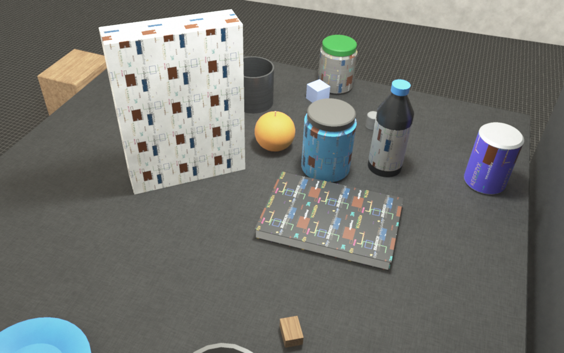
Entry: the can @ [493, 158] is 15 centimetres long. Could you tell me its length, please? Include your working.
Physical span: about 15.0 cm (from the question)
So the length is 15.0 cm.
